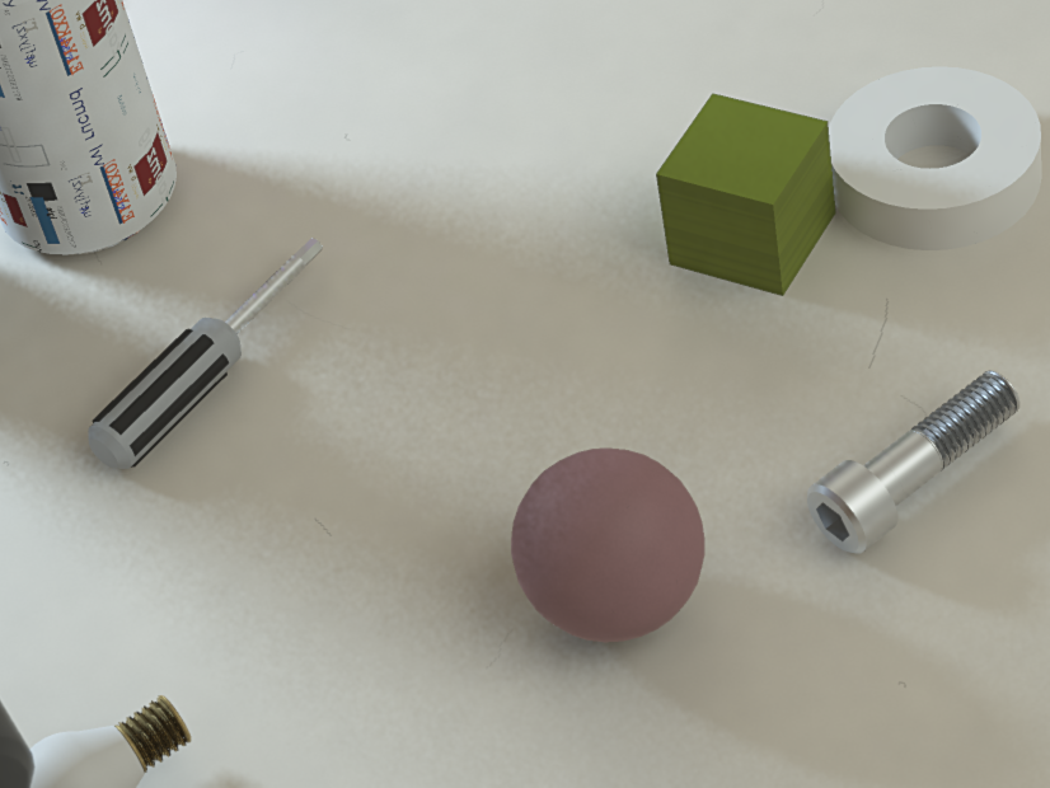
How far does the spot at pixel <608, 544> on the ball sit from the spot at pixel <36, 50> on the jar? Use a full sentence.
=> The 3D distance between the spot at pixel <36, 50> on the jar and the spot at pixel <608, 544> on the ball comes to 26.8 cm.
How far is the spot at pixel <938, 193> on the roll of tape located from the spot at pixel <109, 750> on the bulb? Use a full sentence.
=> Measured in 3D, the distance from the spot at pixel <938, 193> on the roll of tape to the spot at pixel <109, 750> on the bulb is 32.6 cm.
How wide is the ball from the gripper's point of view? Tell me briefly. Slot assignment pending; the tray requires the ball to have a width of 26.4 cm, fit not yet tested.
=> The width of the ball is 5.5 cm.
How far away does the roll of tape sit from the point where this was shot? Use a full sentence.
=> The range from the camera to the roll of tape is 86.2 cm.
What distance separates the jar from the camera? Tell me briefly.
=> The camera depth at the jar is 87.3 cm.
